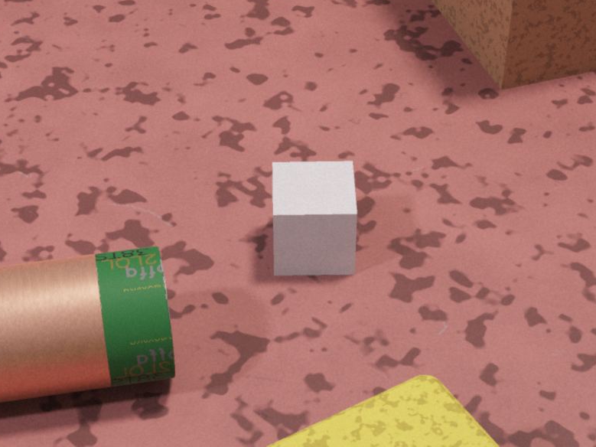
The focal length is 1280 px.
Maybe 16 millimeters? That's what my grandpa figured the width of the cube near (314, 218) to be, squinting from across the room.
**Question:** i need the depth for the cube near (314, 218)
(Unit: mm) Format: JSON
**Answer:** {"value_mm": 337}

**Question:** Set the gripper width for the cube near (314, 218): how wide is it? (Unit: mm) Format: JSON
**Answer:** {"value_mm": 22}

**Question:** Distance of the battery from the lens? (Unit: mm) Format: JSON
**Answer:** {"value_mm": 298}

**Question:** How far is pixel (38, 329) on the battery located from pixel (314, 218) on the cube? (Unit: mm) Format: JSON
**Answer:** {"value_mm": 81}

